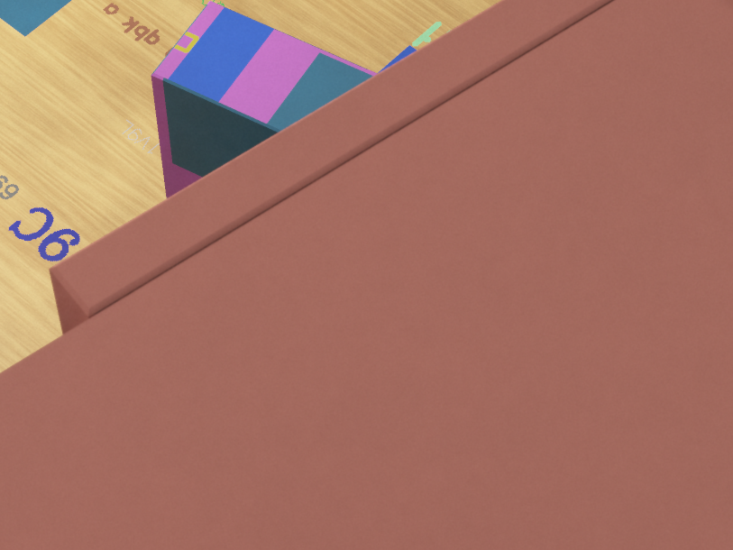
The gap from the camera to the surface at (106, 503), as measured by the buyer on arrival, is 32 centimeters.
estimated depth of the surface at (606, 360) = 33.4 centimeters
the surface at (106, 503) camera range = 32 centimeters
